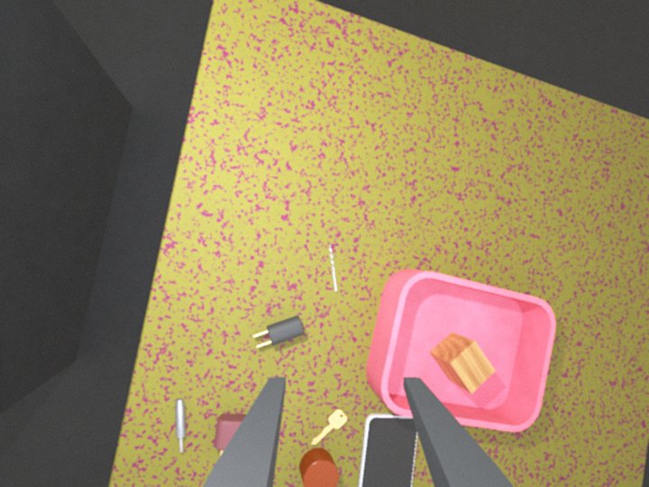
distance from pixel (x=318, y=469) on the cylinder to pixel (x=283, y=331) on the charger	165mm
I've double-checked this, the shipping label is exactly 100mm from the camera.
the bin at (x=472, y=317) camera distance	501mm
